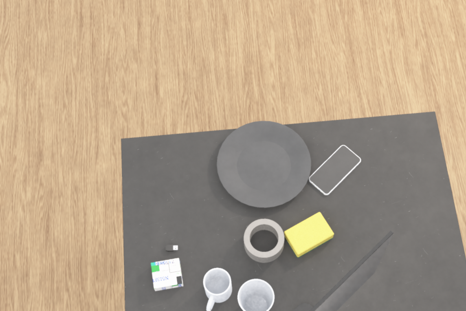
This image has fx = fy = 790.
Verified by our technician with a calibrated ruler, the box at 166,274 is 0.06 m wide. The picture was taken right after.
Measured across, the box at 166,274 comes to 0.06 m.
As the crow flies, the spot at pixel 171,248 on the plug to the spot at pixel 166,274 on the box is 0.06 m.
